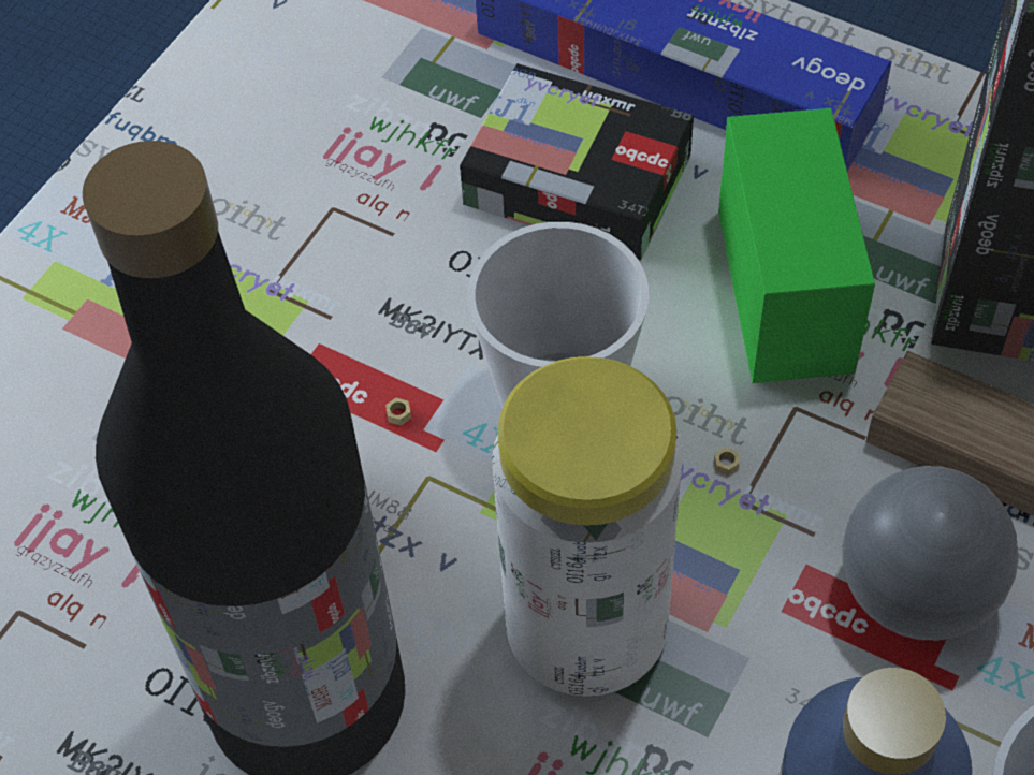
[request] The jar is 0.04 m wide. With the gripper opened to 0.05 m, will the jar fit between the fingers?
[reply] yep
